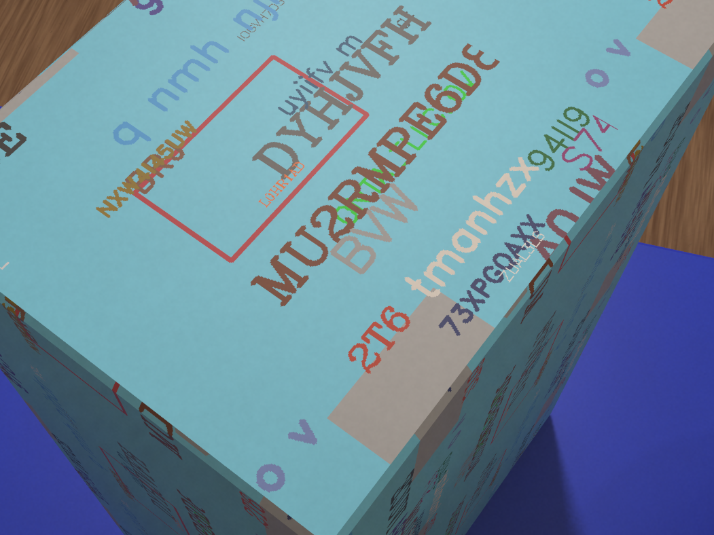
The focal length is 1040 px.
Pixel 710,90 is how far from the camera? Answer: 15.2 cm
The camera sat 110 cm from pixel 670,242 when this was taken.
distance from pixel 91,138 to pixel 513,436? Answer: 12 cm
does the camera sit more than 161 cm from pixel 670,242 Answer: nope
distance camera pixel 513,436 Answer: 20.9 cm
